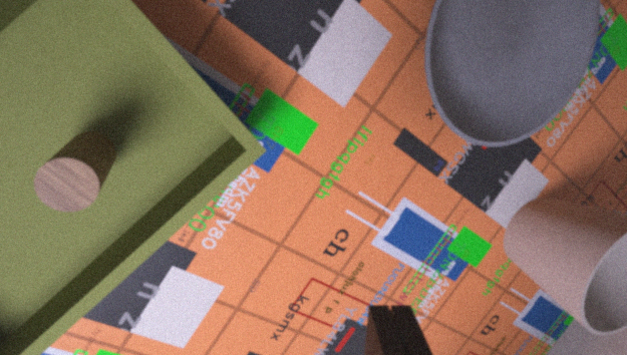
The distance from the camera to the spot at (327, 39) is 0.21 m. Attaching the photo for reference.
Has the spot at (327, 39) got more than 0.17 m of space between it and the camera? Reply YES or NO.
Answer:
YES
